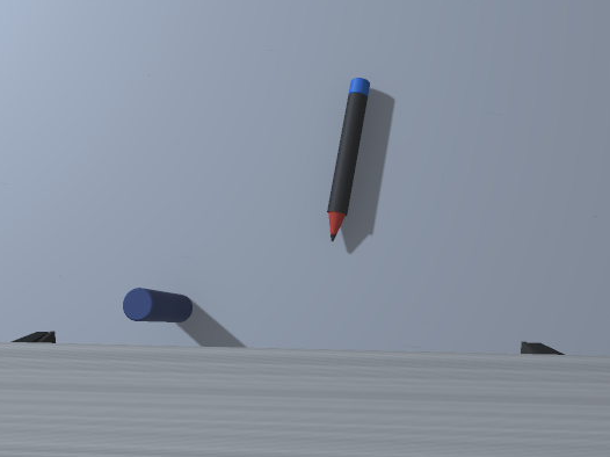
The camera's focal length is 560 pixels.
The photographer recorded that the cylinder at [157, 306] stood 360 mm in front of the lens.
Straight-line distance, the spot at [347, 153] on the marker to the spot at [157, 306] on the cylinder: 171 mm.
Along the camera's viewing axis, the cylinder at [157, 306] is 360 mm out.
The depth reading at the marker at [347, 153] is 412 mm.
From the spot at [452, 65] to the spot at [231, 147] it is 181 mm.
